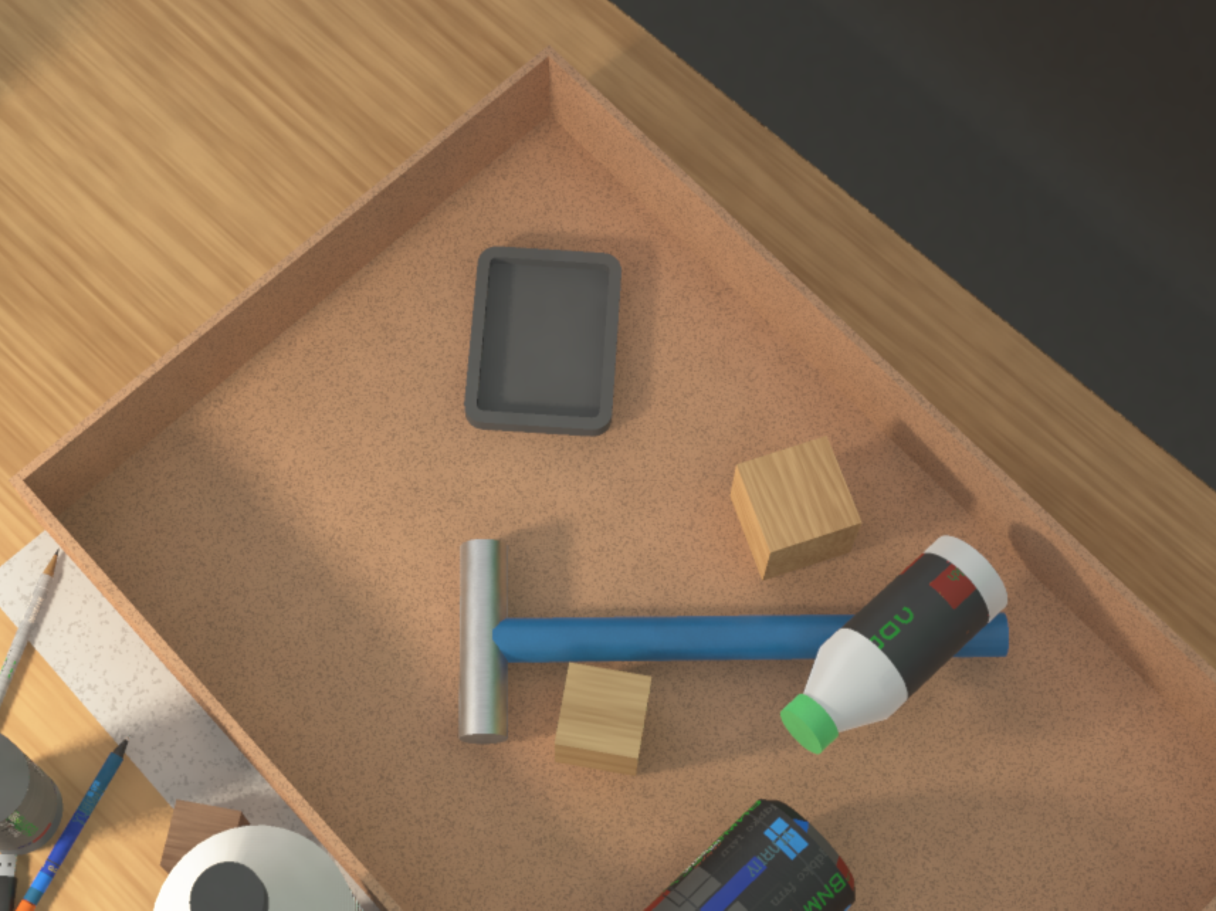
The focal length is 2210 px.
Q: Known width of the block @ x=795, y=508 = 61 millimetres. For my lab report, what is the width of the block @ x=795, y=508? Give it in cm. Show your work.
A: Actual size ≈ 6.1 cm (from the question)
Answer: 6.1 cm
